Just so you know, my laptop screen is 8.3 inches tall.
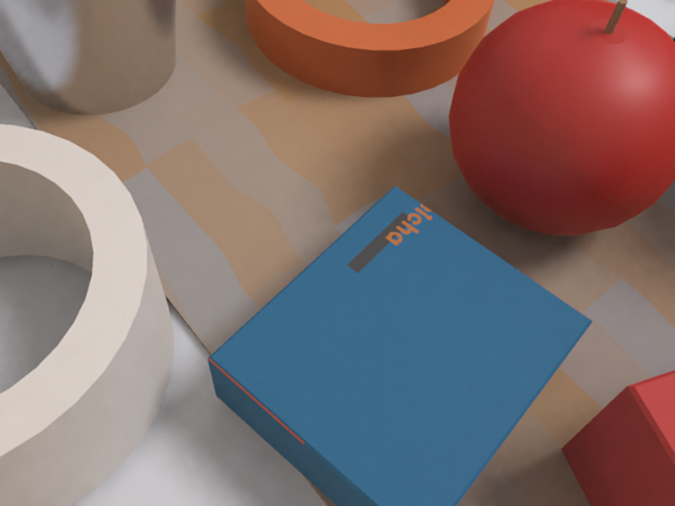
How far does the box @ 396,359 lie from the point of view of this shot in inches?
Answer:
7.2
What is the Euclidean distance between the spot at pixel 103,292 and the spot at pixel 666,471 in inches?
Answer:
5.4
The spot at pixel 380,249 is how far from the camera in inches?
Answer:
8
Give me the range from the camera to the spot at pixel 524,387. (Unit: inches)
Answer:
7.1
